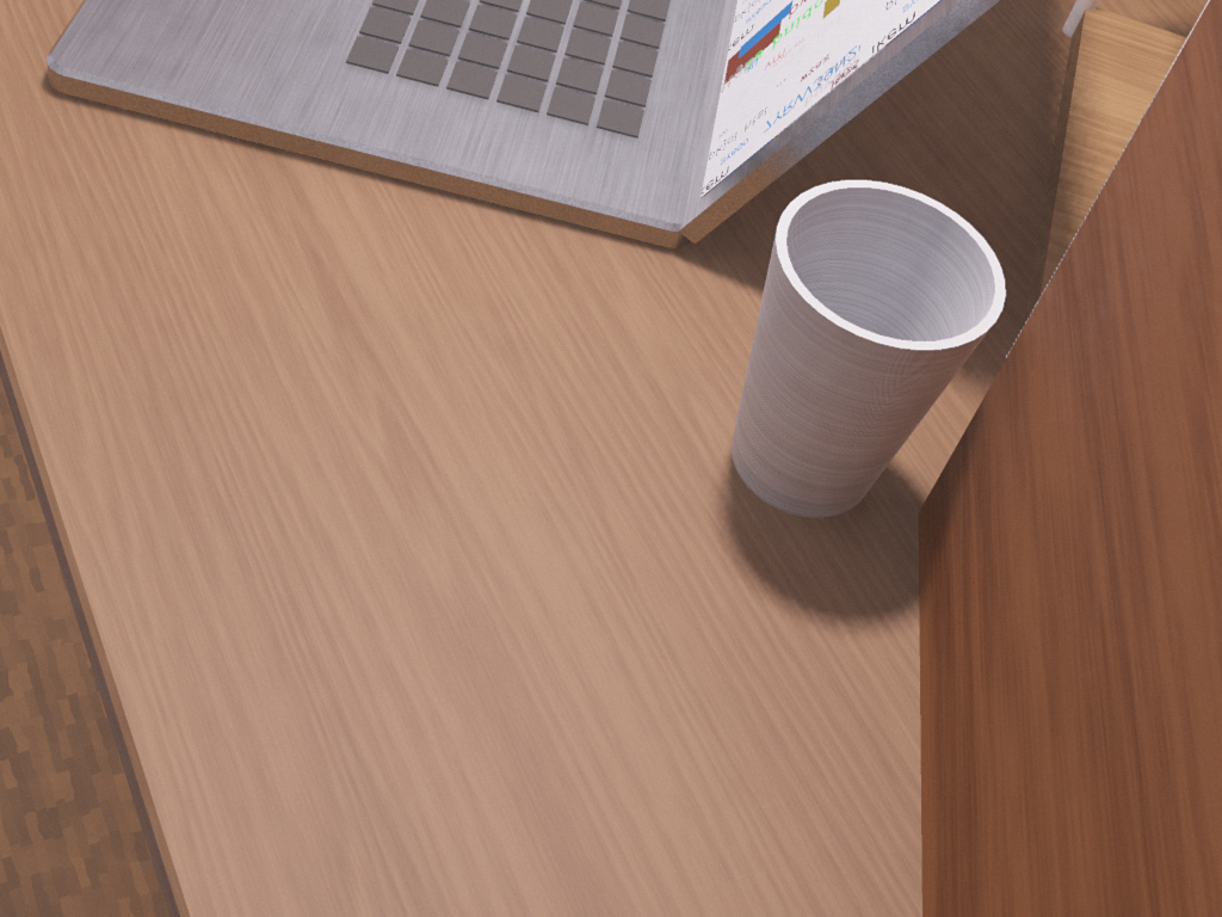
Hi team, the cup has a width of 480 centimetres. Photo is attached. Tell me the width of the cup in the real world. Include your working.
480 centimetres can't be right, so I'll go by the picture.
Distance ≈ 45.3 cm
Endpoints: (765, 286), (928, 408)
Span in pixels = √((928 − 765)² + (408 − 286)²) = 204 px
Focal length ≈ 1580 px
True span = distance × span in pixels ÷ focal length = 45.3 × 204 ÷ 1580 = 5.8 cm
